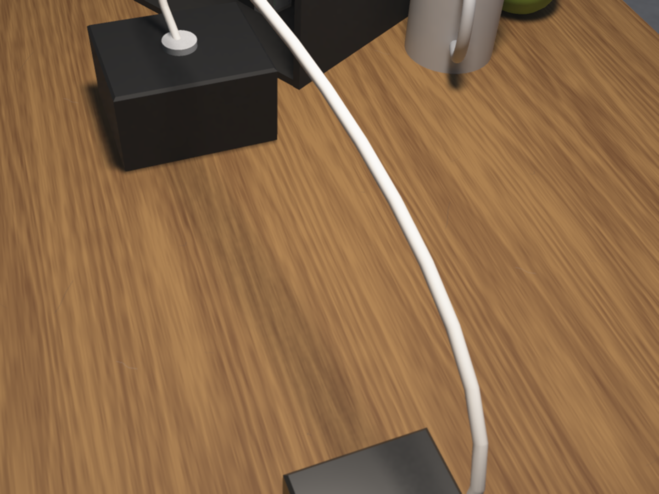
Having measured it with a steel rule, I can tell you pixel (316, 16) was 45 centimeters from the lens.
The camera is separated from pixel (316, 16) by 45 centimeters.
